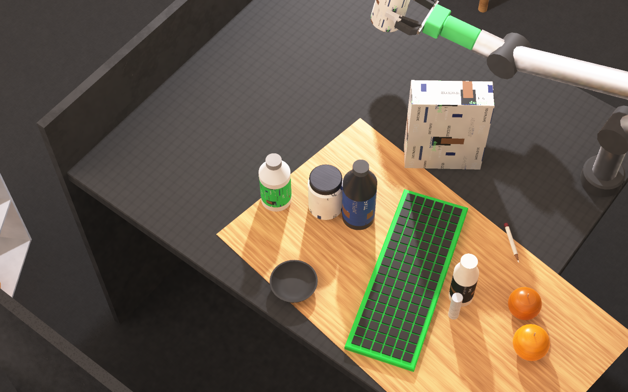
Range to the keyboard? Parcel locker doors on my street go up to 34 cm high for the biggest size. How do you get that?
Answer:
Real size ≈ 12.9 cm
Endpoints: (374, 268), (440, 290)
Size in pixels = √((440 - 374)² + (290 - 268)²) = 70 px
Focal length ≈ 1030 px
Distance = focal length · real size / size in pixels = 1030 · 12.9 / 70 = 189.8 cm
